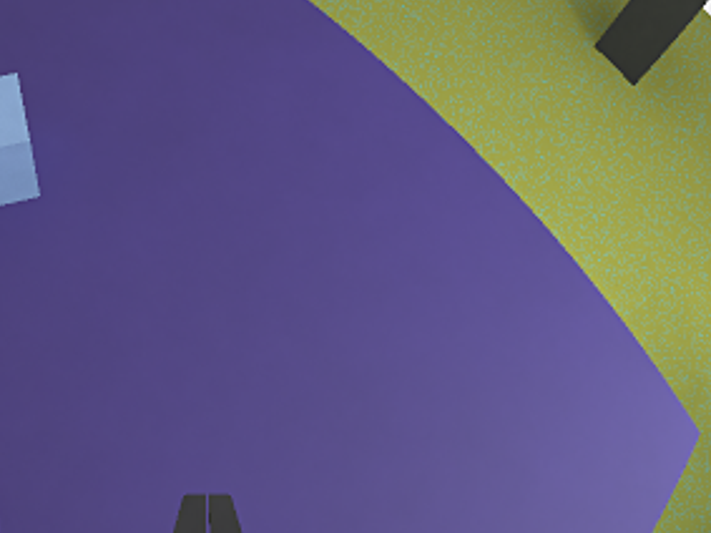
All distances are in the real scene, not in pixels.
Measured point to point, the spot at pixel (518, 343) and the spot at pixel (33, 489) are 233 mm apart.
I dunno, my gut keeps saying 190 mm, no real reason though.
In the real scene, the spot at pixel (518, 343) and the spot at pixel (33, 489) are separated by 233 mm, point to point.
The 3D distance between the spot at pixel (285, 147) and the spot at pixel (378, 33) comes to 1615 mm.
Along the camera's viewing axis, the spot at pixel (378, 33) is 1761 mm out.
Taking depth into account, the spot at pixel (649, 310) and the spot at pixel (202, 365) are 1723 mm apart.
